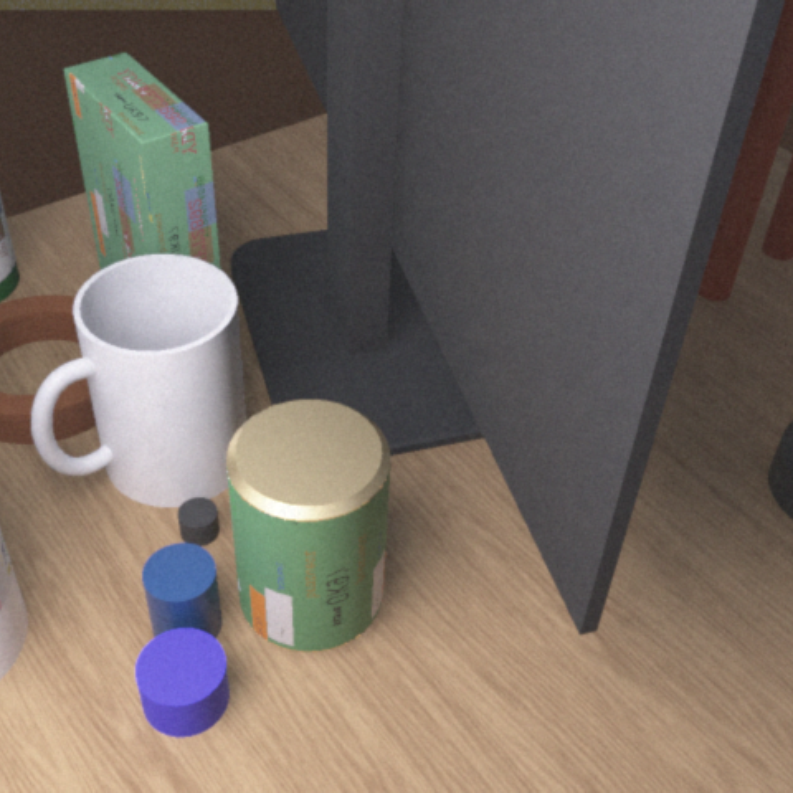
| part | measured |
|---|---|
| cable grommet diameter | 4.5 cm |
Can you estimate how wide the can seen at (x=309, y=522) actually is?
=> approximately 6.9 cm
